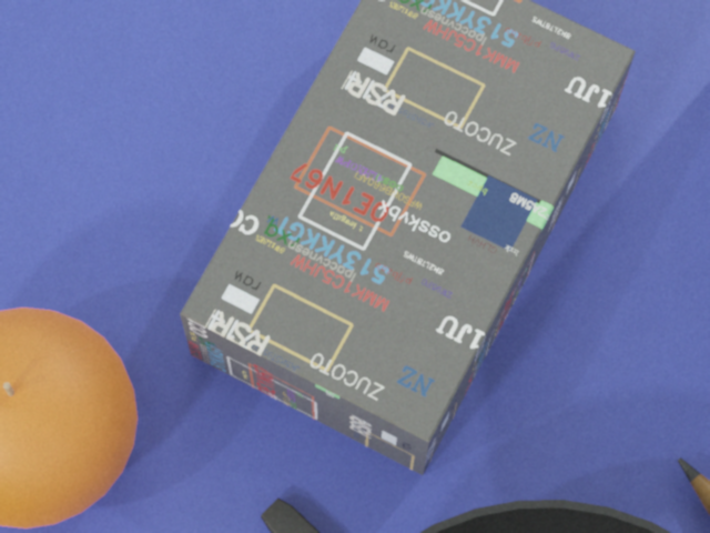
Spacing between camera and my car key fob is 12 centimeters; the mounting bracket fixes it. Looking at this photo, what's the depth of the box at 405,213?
76.3 centimeters
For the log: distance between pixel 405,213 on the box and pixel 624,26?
15.1 centimeters
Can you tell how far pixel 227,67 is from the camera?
84.5 centimeters
